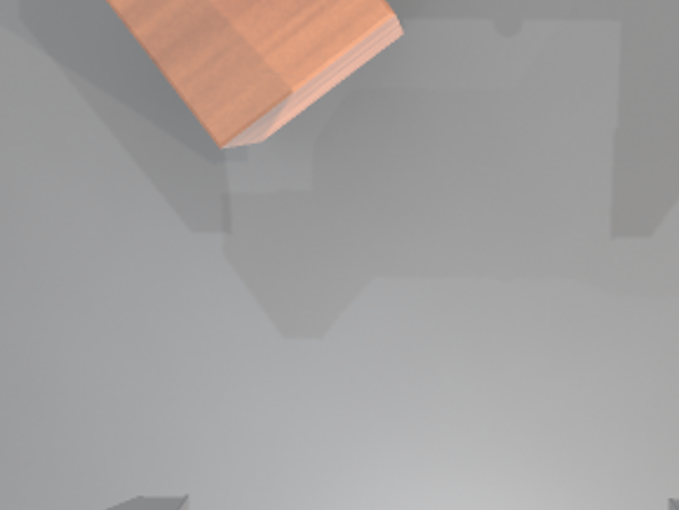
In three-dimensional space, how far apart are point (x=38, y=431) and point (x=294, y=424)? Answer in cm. 5.3
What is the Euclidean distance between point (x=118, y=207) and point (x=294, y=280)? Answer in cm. 3.7
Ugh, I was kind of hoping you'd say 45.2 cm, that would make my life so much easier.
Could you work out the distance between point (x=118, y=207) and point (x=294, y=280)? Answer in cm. 3.7
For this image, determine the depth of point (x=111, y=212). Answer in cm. 18.1
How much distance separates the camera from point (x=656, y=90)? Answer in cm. 16.6
